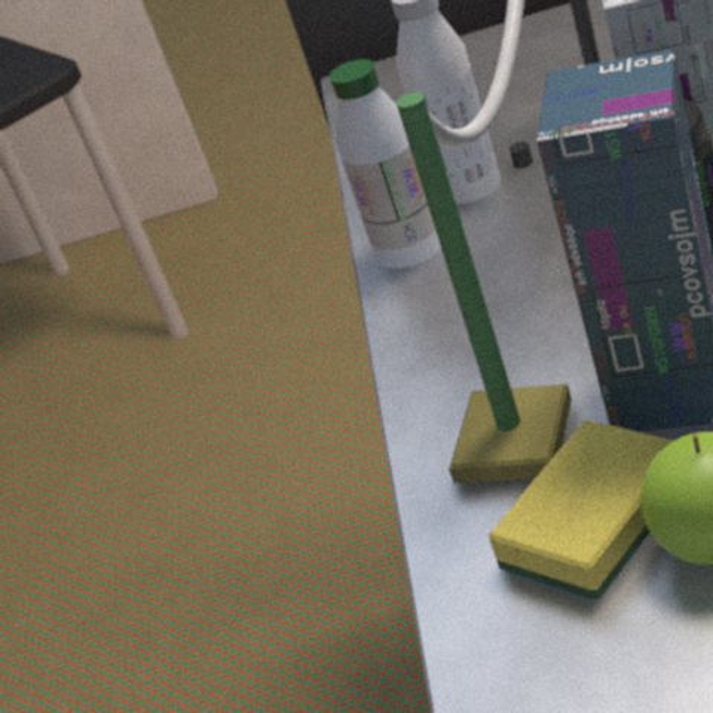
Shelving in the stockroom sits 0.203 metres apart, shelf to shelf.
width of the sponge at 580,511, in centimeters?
6.6
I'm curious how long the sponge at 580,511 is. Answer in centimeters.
9.9
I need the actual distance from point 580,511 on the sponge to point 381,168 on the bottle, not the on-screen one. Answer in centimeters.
32.9
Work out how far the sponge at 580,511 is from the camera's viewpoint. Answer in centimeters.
77.3
